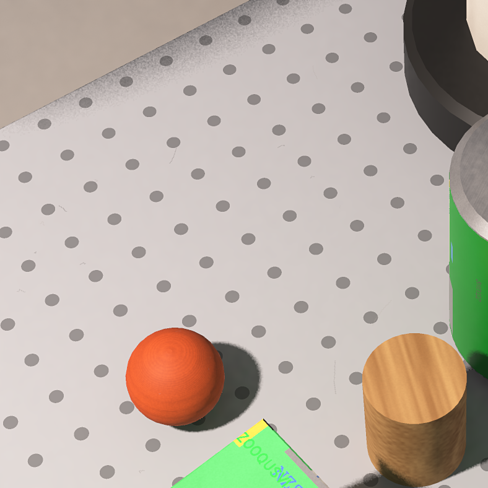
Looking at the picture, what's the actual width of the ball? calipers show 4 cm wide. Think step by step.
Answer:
Physical span ≈ 4.0 cm (your figure)
There's nothing to calculate: the width is 4.0 cm.
